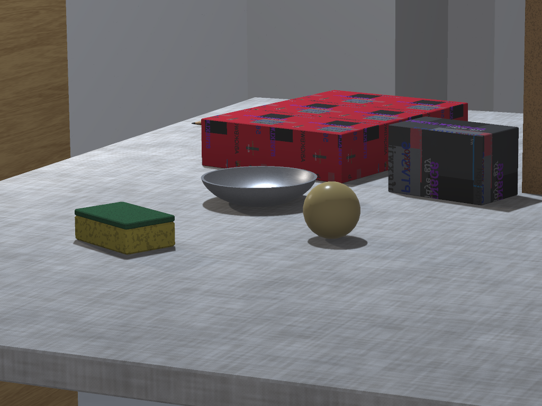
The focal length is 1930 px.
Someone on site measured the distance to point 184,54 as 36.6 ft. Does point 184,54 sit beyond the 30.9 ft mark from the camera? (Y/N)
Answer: Y.
